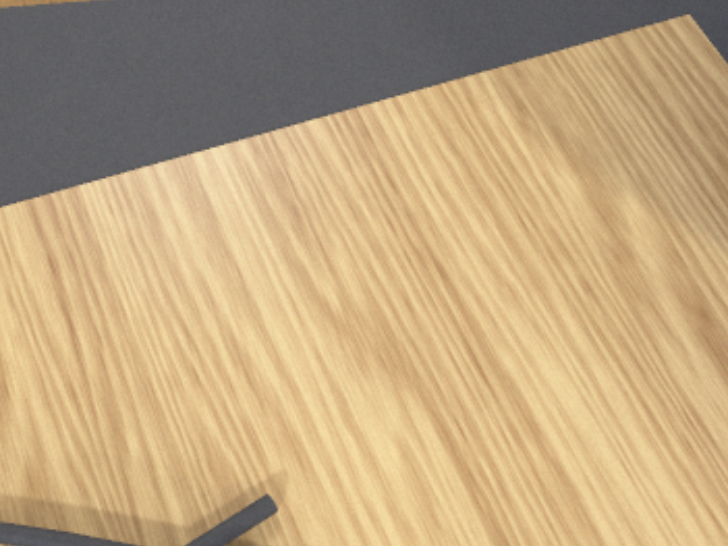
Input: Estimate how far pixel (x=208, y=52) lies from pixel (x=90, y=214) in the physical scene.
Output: 64 millimeters
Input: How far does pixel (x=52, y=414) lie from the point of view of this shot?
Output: 244 millimeters
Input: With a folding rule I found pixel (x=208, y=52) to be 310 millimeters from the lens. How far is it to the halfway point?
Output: 155 millimeters
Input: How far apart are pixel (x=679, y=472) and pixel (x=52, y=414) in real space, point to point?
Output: 145 millimeters
